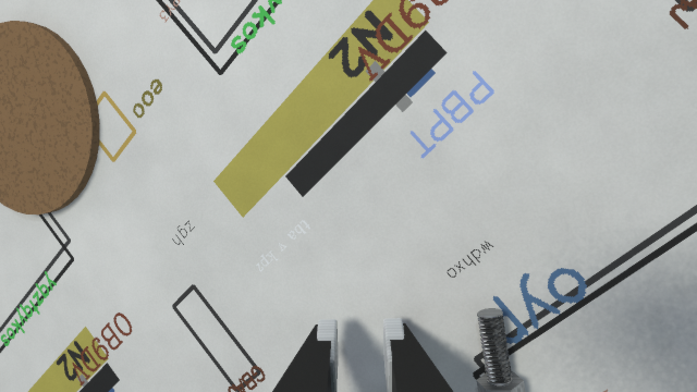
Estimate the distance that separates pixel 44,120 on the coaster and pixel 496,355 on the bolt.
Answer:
A straight line from pixel 44,120 on the coaster to pixel 496,355 on the bolt would be 206 mm long.
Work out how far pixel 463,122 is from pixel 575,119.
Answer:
Measured point to point, pixel 463,122 and pixel 575,119 are 32 mm apart.
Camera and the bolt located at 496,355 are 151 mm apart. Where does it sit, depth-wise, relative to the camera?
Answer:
In camera coordinates, the bolt located at 496,355 has a depth of 151 mm.
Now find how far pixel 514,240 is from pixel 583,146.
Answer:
The Euclidean distance from pixel 583,146 to pixel 514,240 measures 34 mm.
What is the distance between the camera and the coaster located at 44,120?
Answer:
Seen from the camera, the coaster located at 44,120 lies at a depth of 214 mm.
